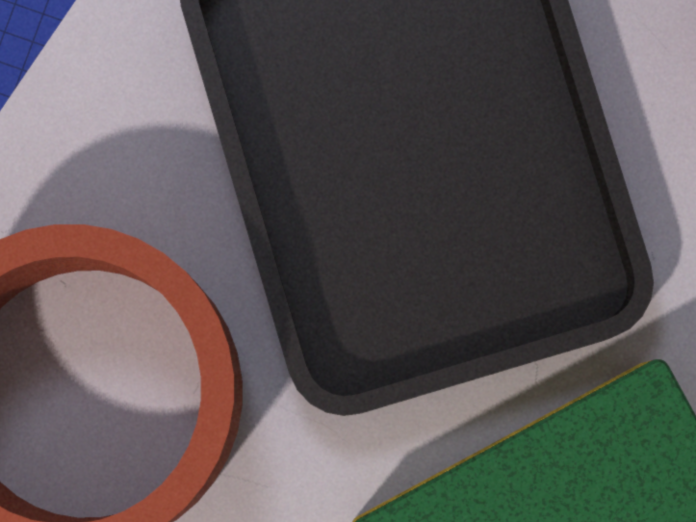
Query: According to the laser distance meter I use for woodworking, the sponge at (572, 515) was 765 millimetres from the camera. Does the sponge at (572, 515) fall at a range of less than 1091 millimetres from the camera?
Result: yes
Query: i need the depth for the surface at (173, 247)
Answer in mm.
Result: 813
